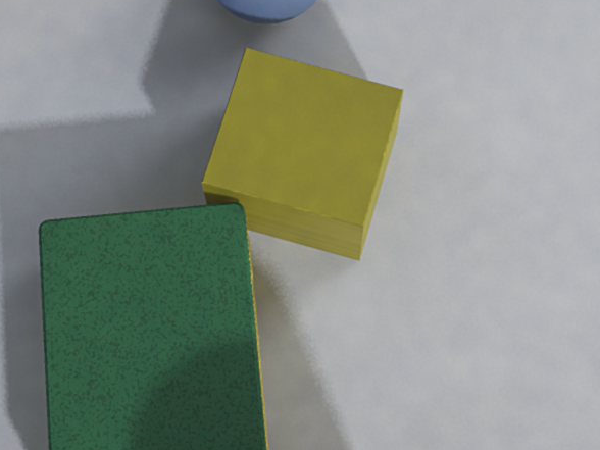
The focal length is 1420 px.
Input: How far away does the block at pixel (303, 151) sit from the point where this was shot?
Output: 17 inches
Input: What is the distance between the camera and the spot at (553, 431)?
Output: 17.6 inches
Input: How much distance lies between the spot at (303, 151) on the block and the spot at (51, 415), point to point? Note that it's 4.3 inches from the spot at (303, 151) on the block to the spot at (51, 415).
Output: 4.3 inches
